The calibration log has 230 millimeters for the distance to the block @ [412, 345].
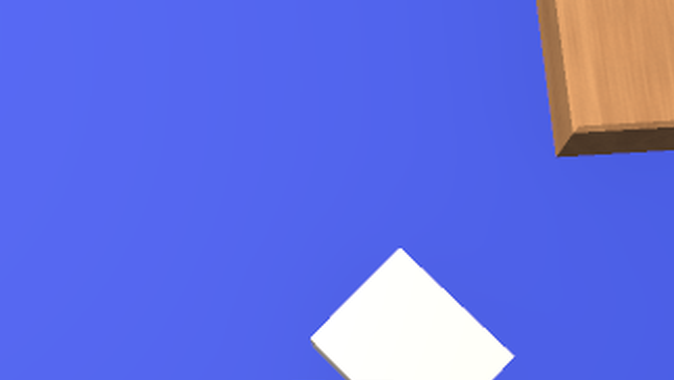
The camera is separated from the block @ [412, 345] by 230 millimeters.
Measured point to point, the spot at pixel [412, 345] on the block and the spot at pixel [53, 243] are 98 millimeters apart.
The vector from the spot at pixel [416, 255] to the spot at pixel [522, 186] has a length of 33 millimeters.
